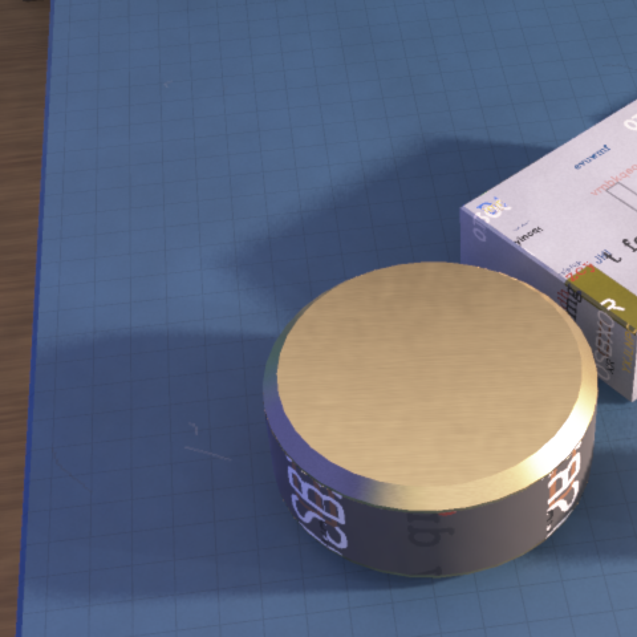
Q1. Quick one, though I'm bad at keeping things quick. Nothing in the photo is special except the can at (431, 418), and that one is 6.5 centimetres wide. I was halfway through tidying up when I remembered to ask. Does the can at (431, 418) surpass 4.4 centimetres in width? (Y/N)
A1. Y

